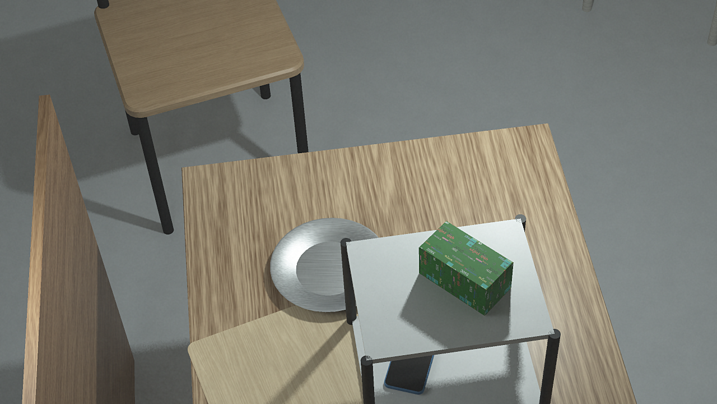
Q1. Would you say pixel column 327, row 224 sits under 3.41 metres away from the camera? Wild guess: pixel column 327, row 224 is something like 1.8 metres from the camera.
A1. yes

